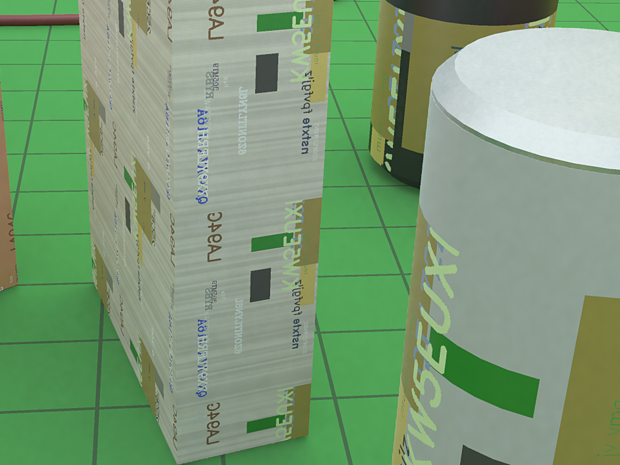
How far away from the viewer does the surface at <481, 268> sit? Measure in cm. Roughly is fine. about 21 centimeters
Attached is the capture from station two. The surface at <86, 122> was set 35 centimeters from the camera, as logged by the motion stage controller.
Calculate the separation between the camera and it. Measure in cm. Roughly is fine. 35 centimeters
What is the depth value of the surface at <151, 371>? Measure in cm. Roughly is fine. about 31 centimeters
